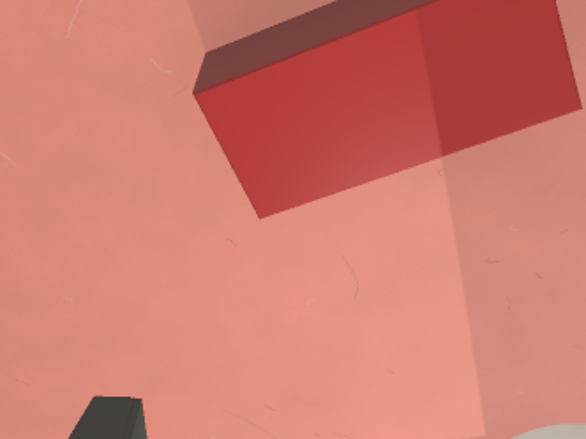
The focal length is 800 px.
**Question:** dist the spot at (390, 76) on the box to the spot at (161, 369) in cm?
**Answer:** 19.4

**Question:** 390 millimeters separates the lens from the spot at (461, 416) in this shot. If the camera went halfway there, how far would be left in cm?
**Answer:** 19.5

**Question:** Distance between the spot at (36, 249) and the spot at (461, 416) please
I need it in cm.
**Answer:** 21.4

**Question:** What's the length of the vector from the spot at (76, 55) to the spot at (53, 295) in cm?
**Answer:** 11.5

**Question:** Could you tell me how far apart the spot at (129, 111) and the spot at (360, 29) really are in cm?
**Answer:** 10.3

